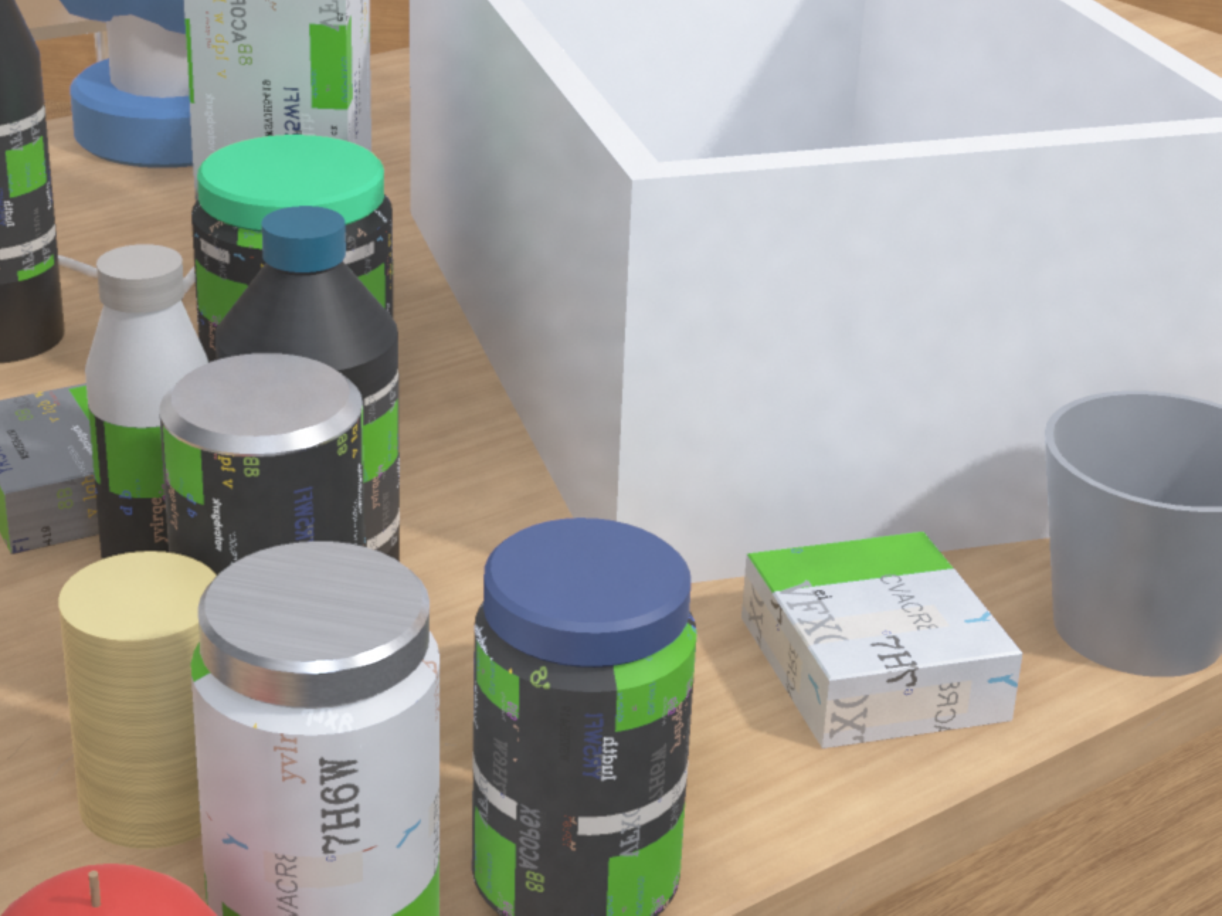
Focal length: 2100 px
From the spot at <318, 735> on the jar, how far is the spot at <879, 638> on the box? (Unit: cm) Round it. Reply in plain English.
About 25cm, straight-line.
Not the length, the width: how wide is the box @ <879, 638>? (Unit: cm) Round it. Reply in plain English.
Maybe 8cm.
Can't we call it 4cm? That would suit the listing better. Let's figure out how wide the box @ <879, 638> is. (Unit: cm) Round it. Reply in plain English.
I'd say 8cm.
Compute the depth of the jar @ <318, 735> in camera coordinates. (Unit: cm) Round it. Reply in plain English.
Estimated at 56cm.
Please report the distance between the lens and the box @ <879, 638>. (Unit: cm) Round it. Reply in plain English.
Around 73cm.
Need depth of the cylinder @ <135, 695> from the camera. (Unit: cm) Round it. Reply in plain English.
Close to 64cm.
